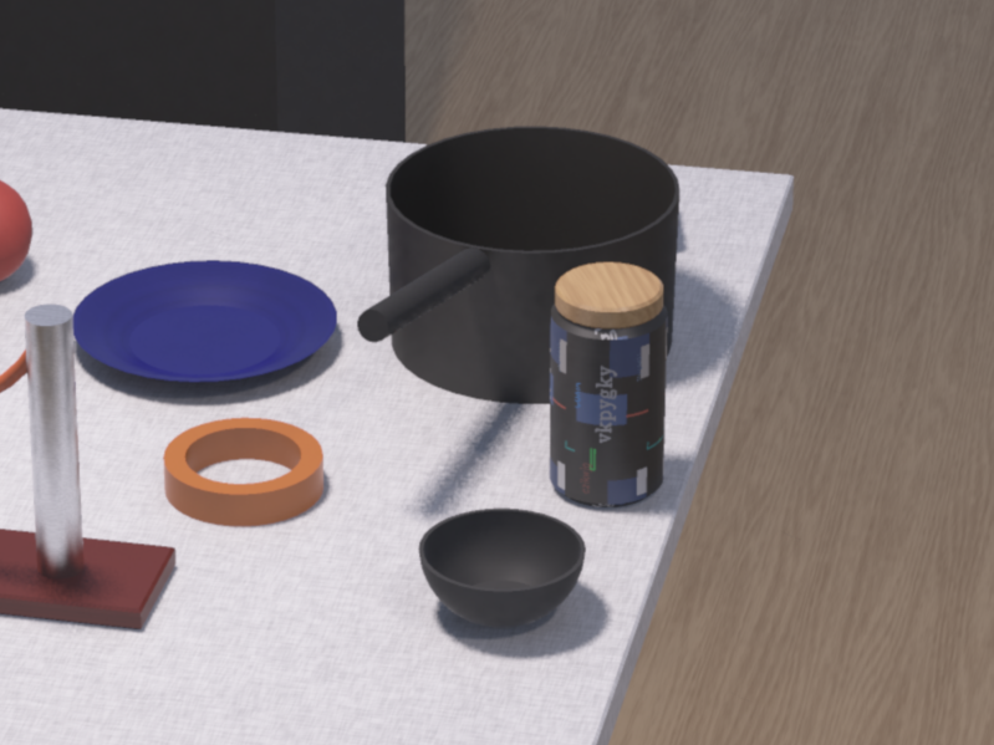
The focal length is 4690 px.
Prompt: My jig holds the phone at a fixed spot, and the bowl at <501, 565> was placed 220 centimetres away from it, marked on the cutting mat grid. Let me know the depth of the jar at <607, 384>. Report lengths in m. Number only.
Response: 2.22

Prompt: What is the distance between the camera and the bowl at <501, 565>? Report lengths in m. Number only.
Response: 2.2

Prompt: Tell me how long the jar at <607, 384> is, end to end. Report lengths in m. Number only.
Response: 0.12

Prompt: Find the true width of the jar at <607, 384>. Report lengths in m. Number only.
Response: 0.05

